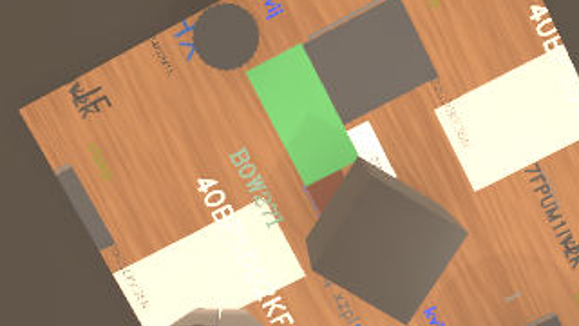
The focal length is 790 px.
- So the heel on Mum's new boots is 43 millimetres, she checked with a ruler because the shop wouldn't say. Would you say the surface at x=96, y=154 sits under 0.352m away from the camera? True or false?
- false
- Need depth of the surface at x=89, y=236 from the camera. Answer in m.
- The depth is 0.459m.
